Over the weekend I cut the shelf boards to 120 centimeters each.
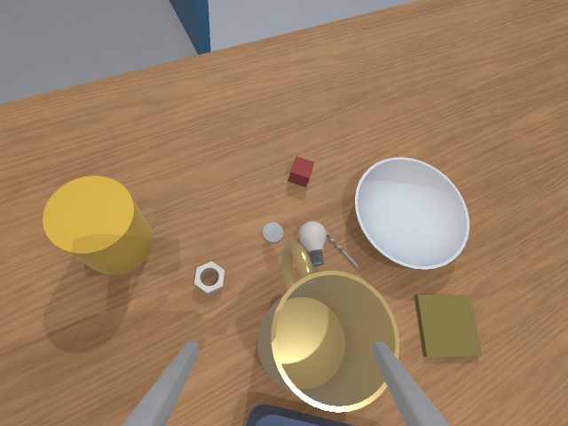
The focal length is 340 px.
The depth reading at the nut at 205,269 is 31.8 centimeters.
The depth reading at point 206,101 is 40.3 centimeters.
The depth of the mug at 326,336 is 31.9 centimeters.
